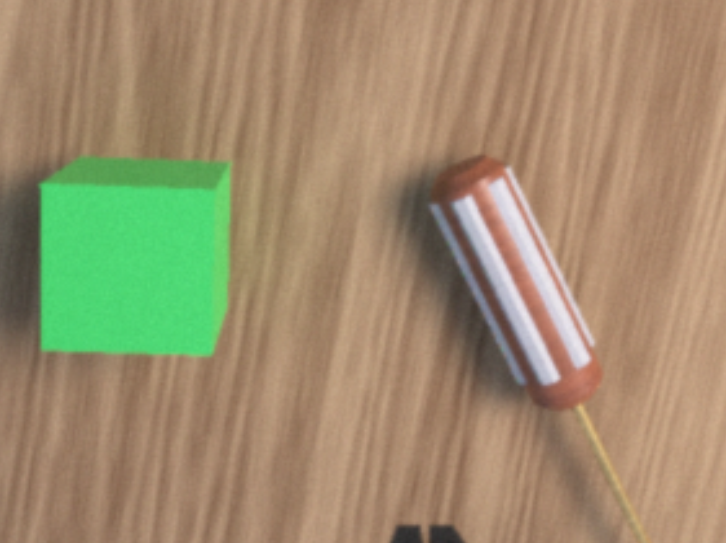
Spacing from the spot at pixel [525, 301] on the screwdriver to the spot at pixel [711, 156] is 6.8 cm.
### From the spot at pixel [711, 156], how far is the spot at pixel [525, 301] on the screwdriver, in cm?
6.8 cm

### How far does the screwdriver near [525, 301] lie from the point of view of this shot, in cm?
It's 27.9 cm away.

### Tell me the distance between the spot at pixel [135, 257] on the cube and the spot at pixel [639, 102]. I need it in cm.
I get 14 cm.

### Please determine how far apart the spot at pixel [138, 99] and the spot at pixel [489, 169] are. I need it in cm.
It comes to 9.6 cm.

